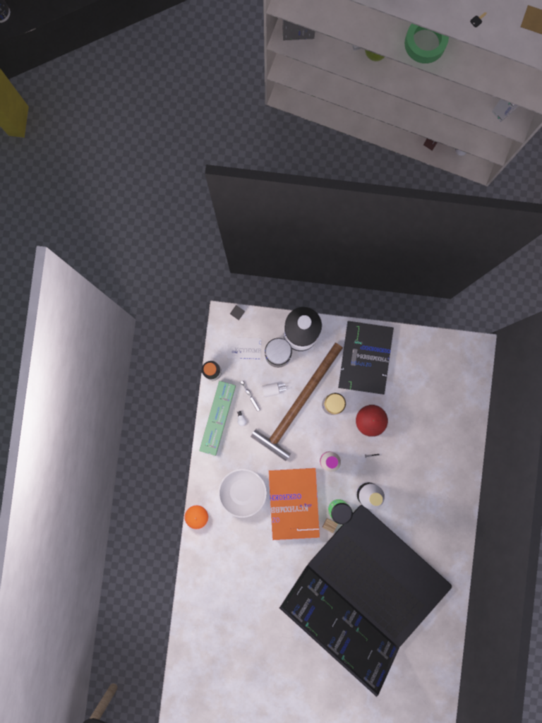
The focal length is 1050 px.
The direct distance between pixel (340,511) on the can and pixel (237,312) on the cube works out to 0.57 m.
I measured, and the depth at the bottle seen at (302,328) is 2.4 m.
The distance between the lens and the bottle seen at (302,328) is 2.4 m.
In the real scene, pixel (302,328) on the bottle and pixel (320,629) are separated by 0.73 m, point to point.
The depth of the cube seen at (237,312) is 2.68 m.
